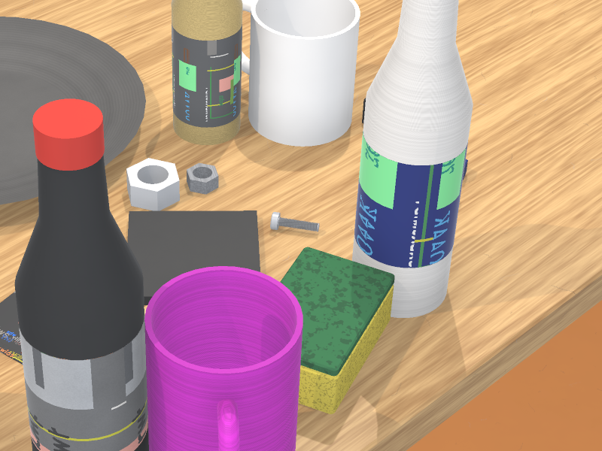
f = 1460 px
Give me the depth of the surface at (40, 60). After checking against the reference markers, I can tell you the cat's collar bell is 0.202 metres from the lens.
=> 1.067 metres.
